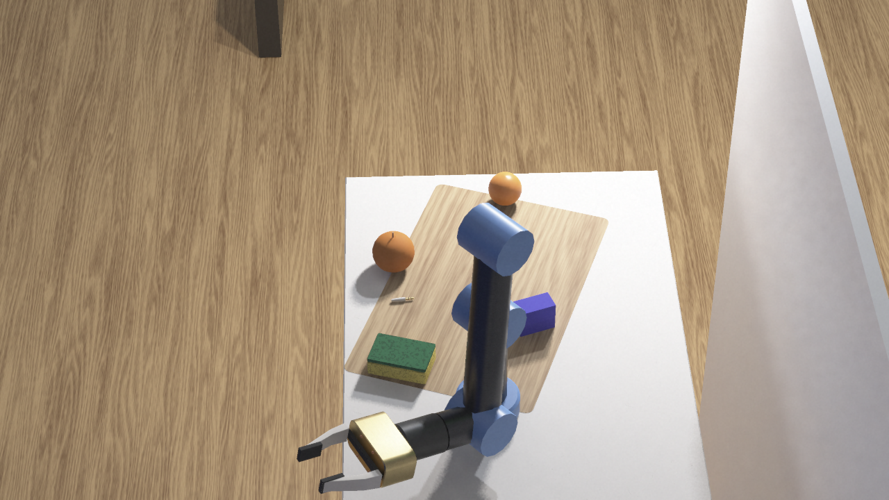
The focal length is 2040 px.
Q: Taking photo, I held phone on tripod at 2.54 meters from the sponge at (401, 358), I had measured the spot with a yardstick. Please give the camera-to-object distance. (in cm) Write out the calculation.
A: Distance from the camera ≈ 254.0 cm (from the question)
There's nothing to calculate: the depth is 254.0 cm.
